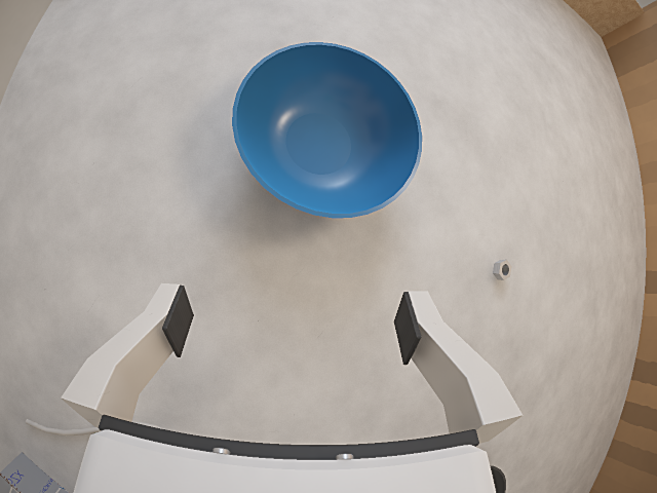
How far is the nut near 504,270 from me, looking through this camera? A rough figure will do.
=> around 30 cm
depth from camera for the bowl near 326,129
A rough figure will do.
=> around 25 cm
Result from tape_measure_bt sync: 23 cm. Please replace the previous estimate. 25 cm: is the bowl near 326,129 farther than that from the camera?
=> no
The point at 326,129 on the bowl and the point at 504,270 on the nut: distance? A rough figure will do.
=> around 22 cm
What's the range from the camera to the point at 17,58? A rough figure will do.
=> around 65 cm
